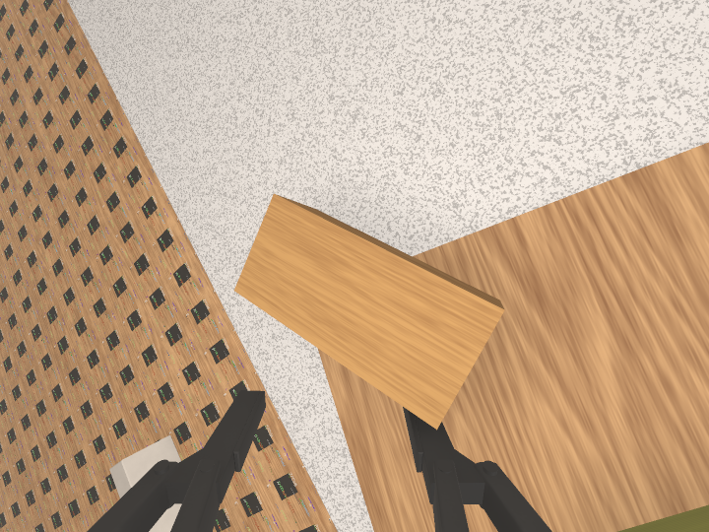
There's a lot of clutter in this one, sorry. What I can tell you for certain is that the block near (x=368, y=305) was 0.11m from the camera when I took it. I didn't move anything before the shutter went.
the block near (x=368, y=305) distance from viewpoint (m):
0.11
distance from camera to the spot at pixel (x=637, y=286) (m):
0.109
